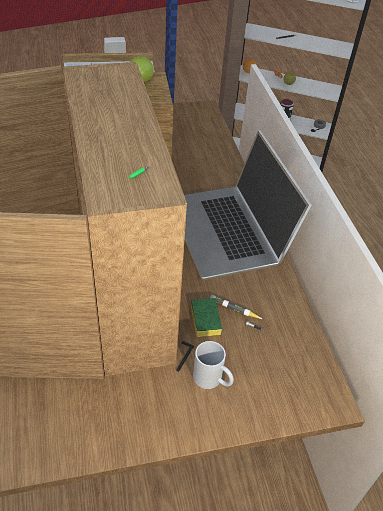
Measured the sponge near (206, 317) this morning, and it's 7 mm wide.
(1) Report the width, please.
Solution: That 7 mm doesn't fit this picture. I'd estimate 7 centimetres.
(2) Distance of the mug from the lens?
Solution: Estimated at 125 centimetres.
